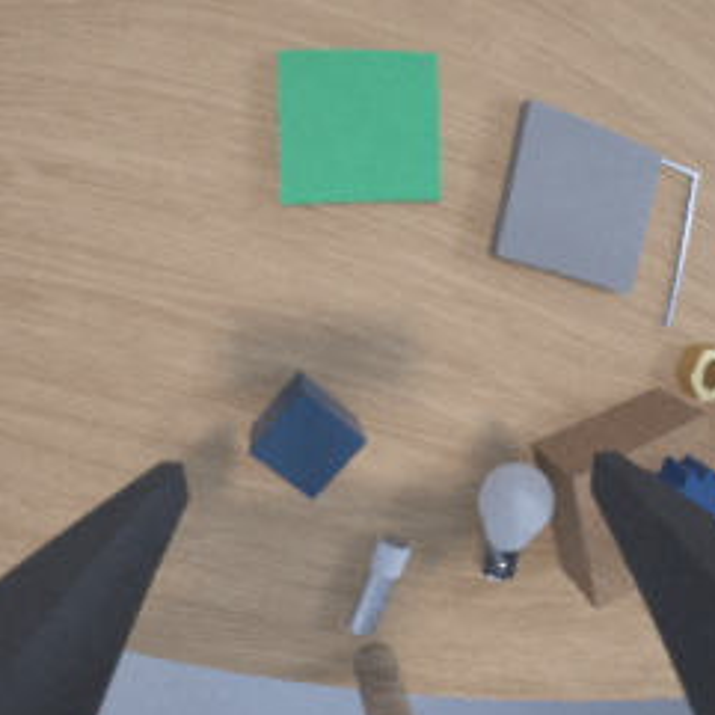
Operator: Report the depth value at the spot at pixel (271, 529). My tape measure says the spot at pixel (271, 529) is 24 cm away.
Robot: 24 cm
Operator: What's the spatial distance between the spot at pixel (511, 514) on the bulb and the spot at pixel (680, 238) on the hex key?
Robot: roughly 15.3 cm
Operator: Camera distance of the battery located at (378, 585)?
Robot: roughly 23.9 cm
